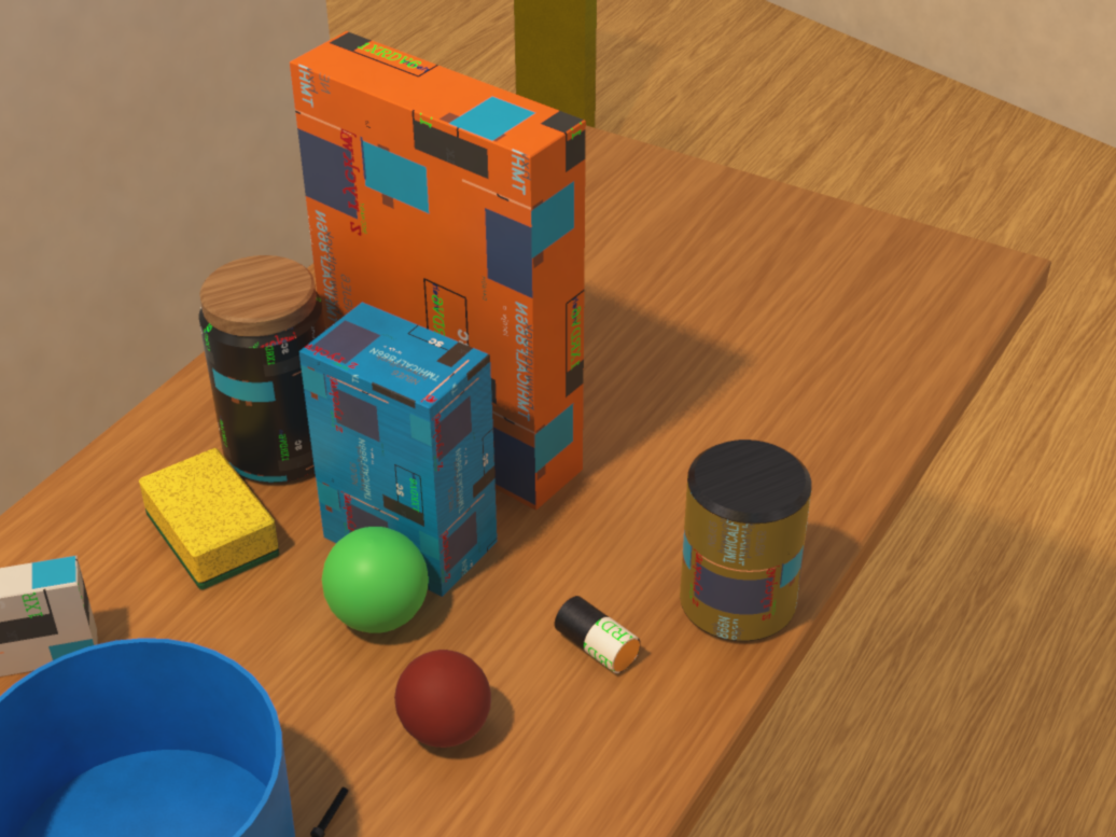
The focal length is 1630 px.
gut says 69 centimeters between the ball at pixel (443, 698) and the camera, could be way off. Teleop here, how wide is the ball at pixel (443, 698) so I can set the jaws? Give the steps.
Distance from the camera ≈ 94.2 cm
Edge pixels: (394, 698), (490, 698)
Apparent size = 490 - 394 = 96 px
Physical size = distance from the camera · apparent size / focal length = 94.2 · 96 / 1630 = 5.5 cm
